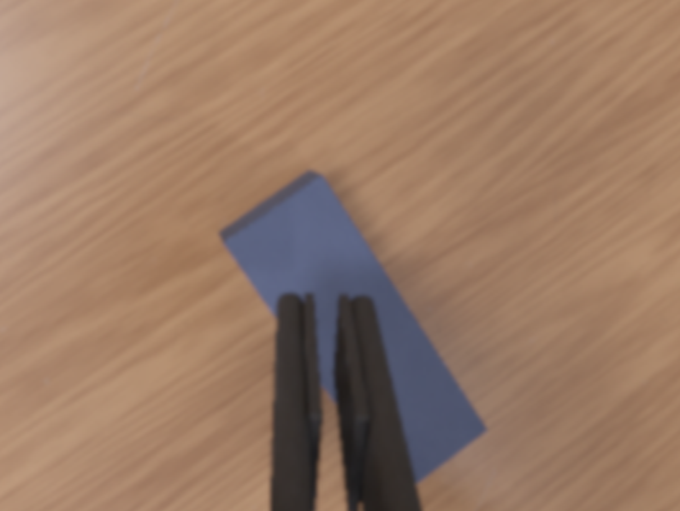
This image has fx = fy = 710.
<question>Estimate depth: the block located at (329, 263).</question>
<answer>16.8 centimeters</answer>
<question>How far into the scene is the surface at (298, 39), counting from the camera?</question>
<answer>17 centimeters</answer>
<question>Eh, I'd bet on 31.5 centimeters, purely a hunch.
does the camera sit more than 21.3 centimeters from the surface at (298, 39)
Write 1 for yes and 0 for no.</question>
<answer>0</answer>
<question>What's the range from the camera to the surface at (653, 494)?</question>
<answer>22.4 centimeters</answer>
